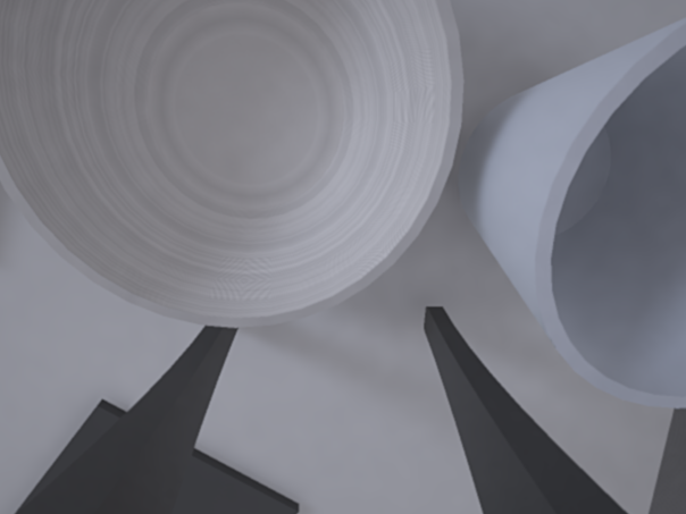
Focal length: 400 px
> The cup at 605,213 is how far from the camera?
14.3cm
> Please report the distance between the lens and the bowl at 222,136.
13.1cm
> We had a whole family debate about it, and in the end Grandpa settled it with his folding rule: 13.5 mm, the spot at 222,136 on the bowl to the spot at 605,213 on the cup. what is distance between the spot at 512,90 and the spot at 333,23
6.4cm
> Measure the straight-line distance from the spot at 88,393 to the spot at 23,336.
3.3cm
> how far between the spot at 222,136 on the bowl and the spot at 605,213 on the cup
It looks closer to 13.5cm, so I'd double-check that 13.5 mm.
